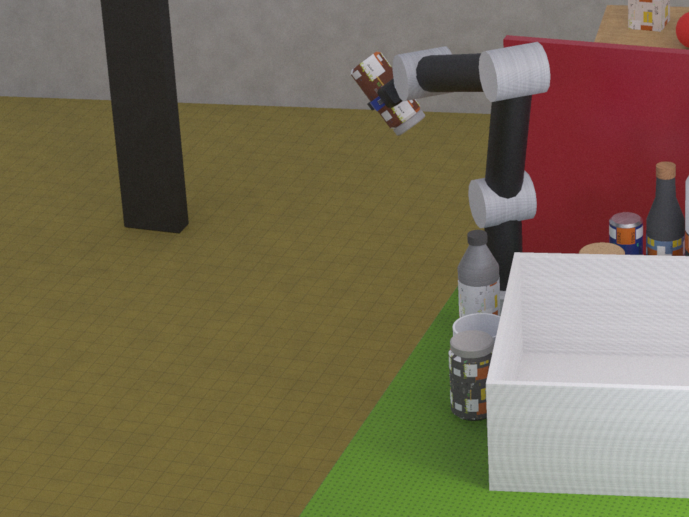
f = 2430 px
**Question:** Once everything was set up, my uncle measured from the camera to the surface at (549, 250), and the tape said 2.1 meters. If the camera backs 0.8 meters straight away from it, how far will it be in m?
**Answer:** 2.9

